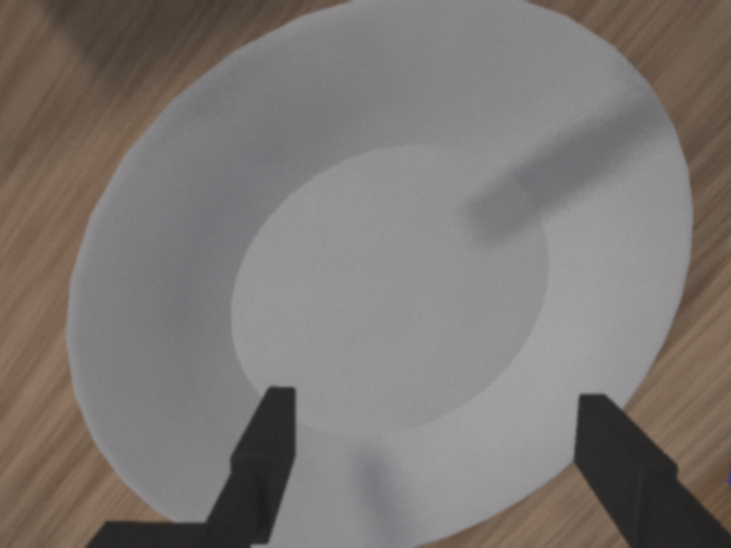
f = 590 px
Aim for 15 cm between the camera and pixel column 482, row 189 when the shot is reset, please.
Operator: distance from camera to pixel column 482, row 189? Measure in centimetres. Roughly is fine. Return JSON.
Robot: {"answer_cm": 19}
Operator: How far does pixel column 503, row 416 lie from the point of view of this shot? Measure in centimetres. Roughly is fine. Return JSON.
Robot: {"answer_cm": 24}
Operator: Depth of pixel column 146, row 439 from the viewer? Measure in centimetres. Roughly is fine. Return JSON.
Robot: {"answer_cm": 18}
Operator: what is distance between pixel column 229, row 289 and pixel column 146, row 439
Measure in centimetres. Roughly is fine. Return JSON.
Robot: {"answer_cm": 5}
